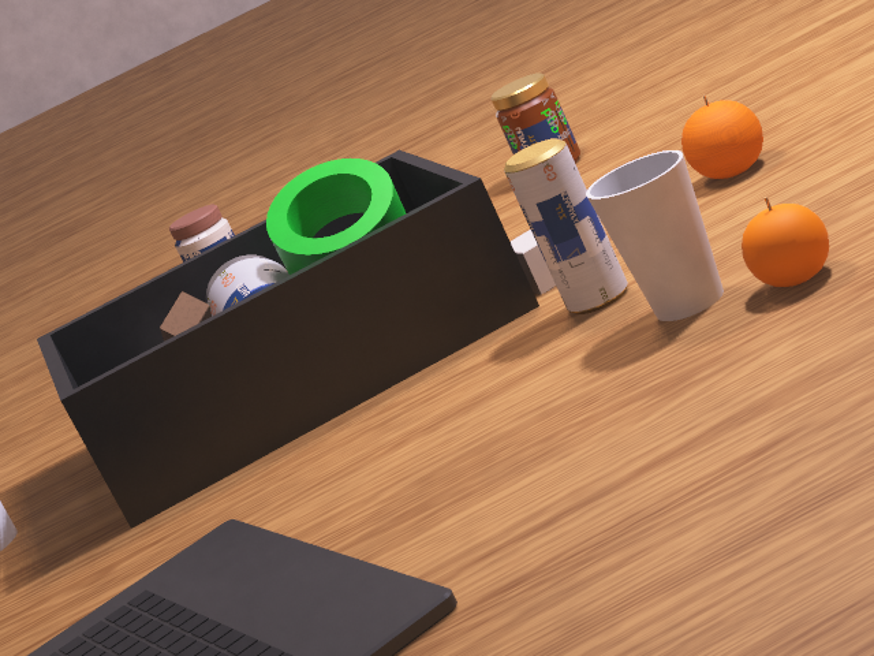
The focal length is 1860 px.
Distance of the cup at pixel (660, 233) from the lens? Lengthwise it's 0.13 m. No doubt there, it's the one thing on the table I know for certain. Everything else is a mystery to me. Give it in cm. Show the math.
Real size ≈ 13.0 cm (given)
Endpoints: (628, 162), (701, 309)
Size in the image = √((701 − 628)² + (309 − 162)²) = 164 px
Distance from the camera = focal length × real size ÷ size in the image = 1860 × 13.0 ÷ 164 = 147.4 cm
